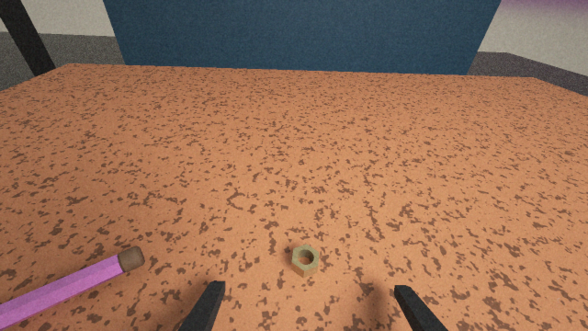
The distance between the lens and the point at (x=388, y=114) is 27.3cm.
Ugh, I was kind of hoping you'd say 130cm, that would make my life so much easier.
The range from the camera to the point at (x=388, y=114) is 27.3cm.
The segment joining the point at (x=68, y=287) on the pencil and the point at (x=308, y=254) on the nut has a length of 10.3cm.
